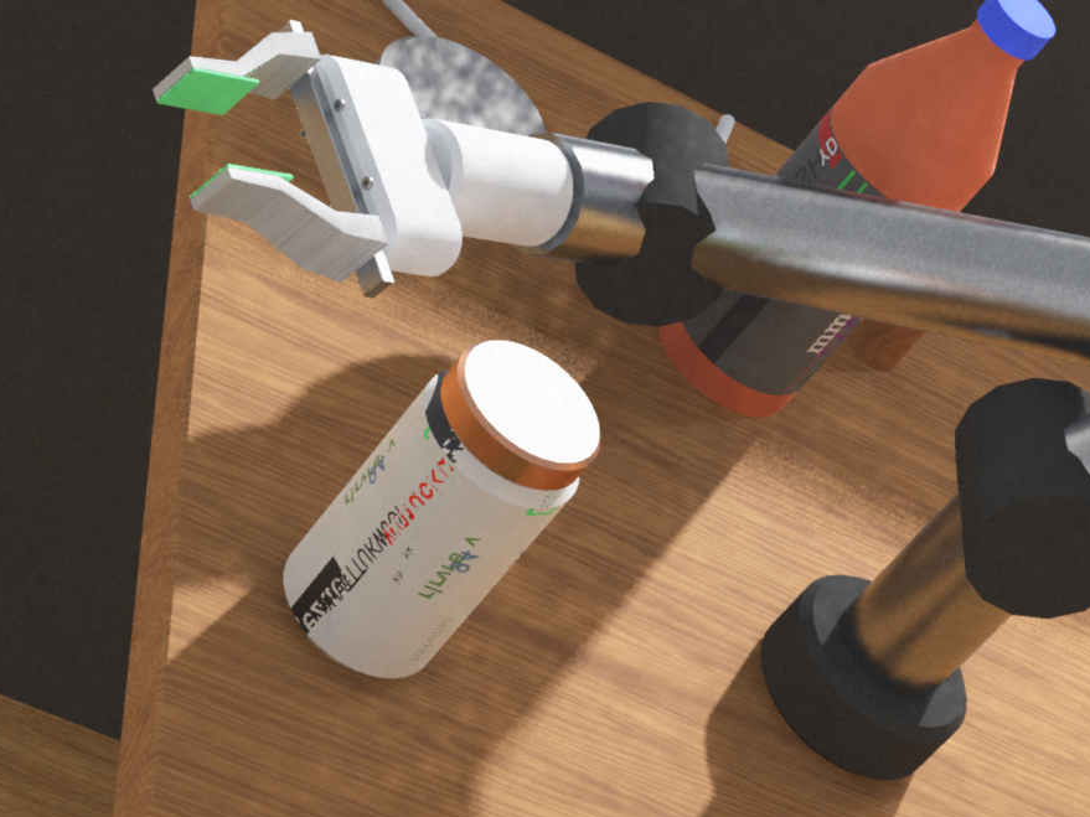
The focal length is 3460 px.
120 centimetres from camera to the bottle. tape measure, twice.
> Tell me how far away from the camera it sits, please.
120 centimetres
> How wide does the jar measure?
5.3 centimetres
